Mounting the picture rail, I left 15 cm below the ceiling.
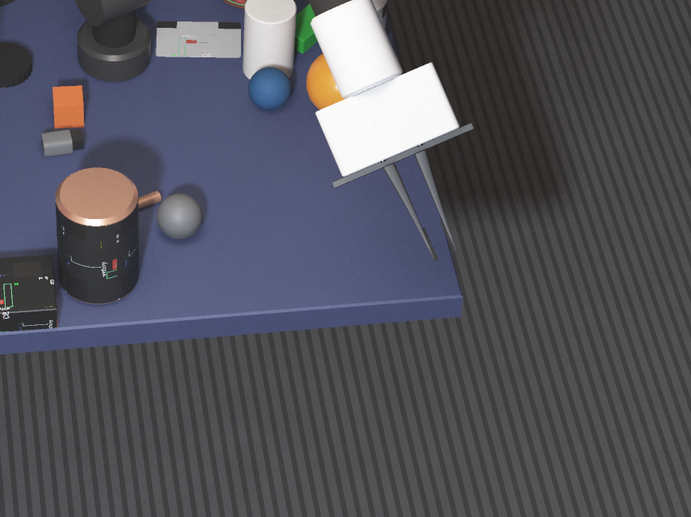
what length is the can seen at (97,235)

About 13 cm.

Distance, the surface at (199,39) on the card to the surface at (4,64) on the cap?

About 20 cm.

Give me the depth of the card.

About 250 cm.

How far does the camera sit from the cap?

About 246 cm.

